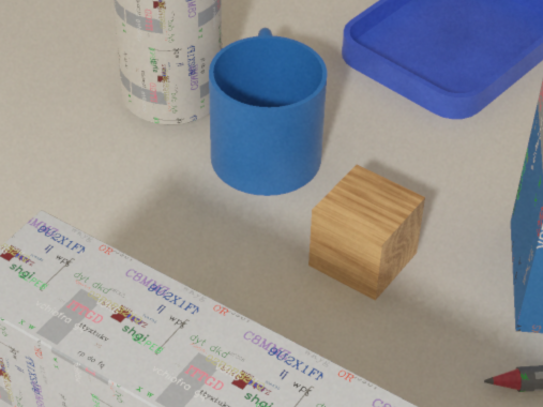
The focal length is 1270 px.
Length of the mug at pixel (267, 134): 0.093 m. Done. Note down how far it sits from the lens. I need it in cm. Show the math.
Real size = 9.3 cm, as given
Opposite edges: (267, 28), (267, 195)
Apparent size = 195 - 28 = 167 px
Depth = focal length × real size / apparent size = 1270 × 9.3 / 167 = 70.7 cm
